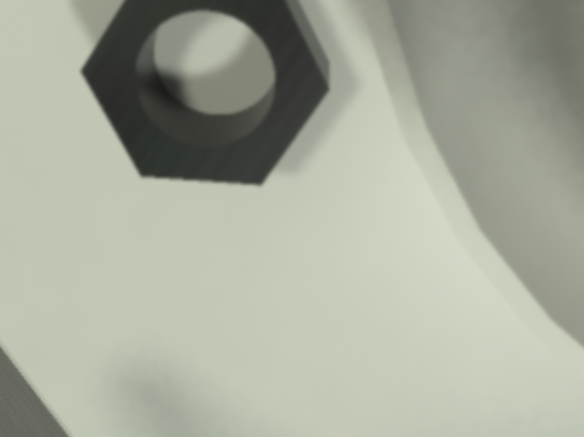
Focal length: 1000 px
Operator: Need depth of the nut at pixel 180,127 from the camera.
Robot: 6.2 in
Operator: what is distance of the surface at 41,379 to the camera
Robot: 7.4 in
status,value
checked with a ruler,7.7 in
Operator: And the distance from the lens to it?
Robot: 7.7 in
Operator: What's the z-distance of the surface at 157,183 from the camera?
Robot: 7.1 in
